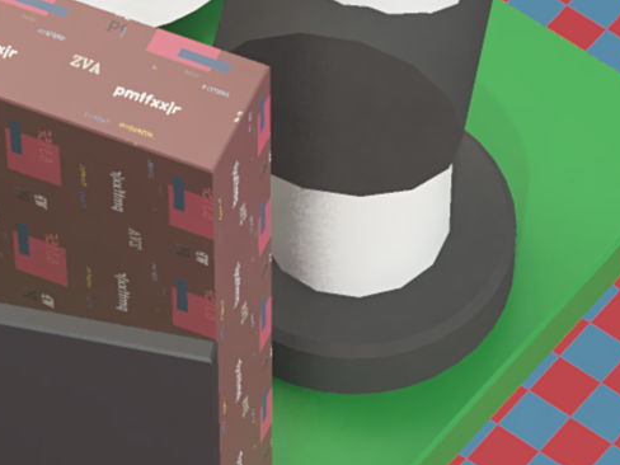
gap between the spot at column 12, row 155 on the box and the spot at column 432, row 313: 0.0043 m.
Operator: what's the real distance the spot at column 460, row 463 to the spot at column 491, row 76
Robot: About 0.95 m apart.
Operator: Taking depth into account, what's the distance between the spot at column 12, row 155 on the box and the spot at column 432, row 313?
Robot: Roughly 0.29 m. The 0.0043 m figure must have the wrong number or unit.
